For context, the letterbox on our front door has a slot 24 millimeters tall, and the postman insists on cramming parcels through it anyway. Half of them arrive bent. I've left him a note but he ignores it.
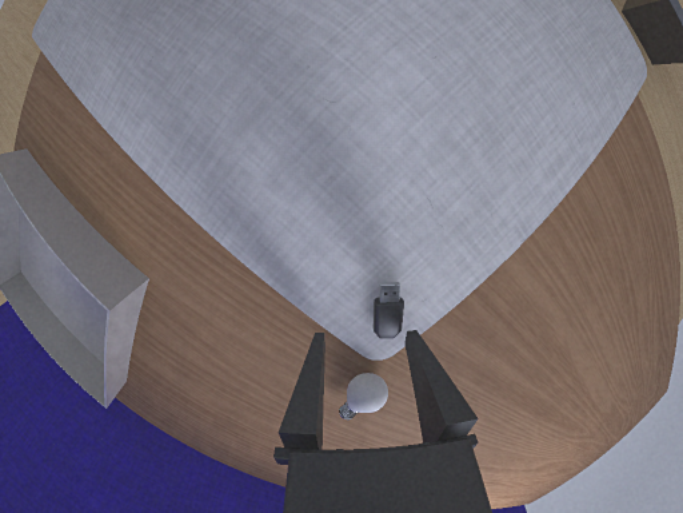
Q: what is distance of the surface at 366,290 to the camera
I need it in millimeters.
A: 168
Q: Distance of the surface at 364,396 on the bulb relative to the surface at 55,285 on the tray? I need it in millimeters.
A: 343
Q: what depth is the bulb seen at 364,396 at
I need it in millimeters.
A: 171
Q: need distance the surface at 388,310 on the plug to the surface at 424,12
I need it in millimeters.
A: 182
